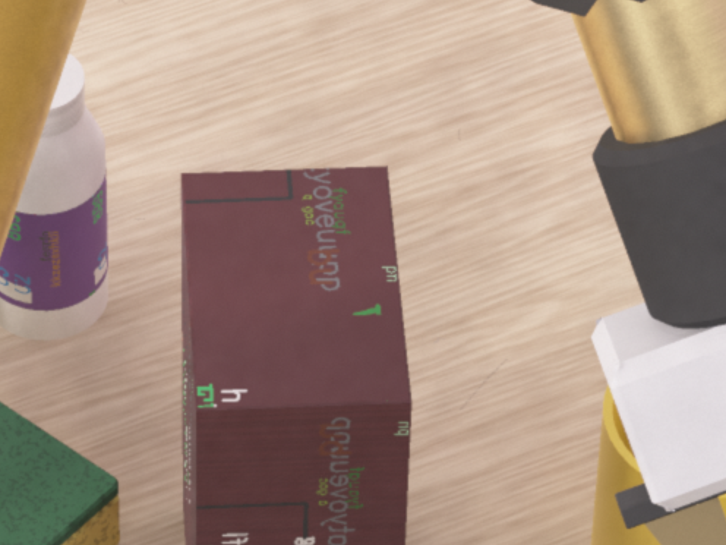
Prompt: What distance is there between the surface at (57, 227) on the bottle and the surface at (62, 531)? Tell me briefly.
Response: Looks like 0.11 m.

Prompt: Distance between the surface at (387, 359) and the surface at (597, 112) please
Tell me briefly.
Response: Roughly 0.32 m.

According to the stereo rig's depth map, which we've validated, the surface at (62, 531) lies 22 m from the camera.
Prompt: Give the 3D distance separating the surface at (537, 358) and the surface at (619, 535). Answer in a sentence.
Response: That's roughly 0.13 m.

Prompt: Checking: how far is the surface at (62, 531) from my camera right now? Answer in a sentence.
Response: That 22 m doesn't fit this picture. I'd estimate 1.57 m.

